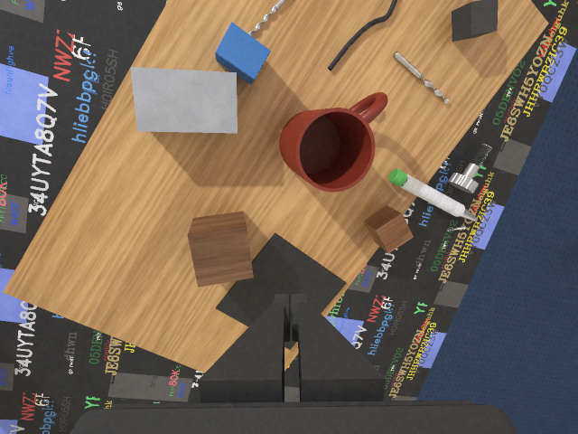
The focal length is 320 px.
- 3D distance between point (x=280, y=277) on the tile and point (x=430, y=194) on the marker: 0.19 metres
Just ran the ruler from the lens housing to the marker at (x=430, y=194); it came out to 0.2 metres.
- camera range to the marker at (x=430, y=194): 0.2 metres
